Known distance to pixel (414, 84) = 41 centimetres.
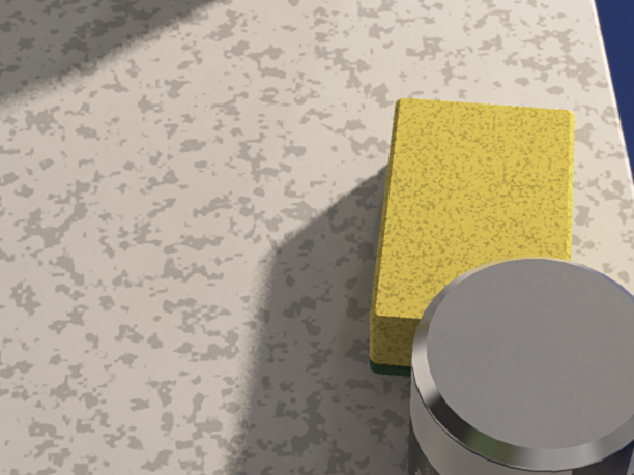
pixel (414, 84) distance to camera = 41 centimetres.
